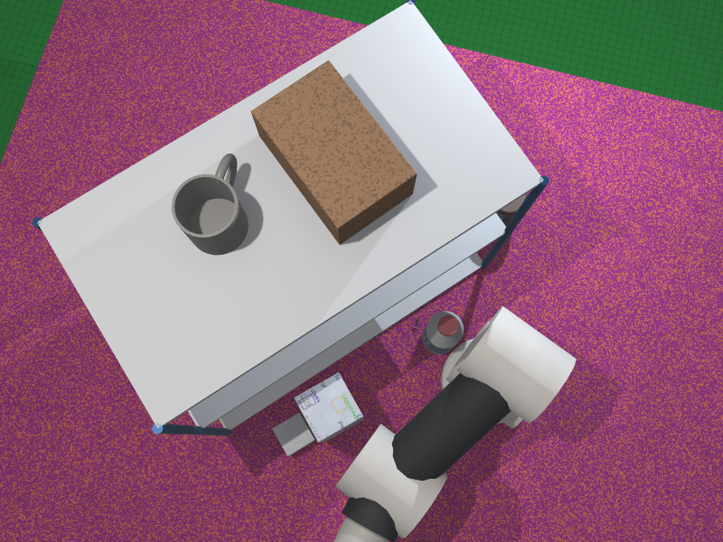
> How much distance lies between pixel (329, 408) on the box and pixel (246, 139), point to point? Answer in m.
0.39 metres
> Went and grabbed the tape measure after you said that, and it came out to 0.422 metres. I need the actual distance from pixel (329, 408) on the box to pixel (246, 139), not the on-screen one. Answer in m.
0.422 metres
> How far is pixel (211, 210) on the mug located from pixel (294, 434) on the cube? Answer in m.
0.508 metres
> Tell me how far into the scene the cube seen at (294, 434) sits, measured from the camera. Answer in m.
1.299 metres
